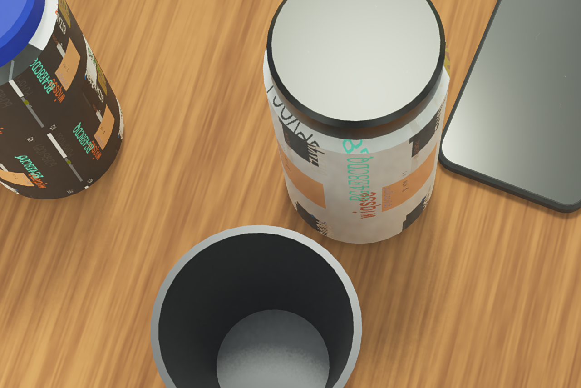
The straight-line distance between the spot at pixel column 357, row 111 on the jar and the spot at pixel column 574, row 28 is 19.1 centimeters.
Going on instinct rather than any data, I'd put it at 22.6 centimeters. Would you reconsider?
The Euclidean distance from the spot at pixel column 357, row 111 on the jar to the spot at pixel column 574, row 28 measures 19.1 centimeters.
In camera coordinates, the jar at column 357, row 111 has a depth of 40.7 centimeters.
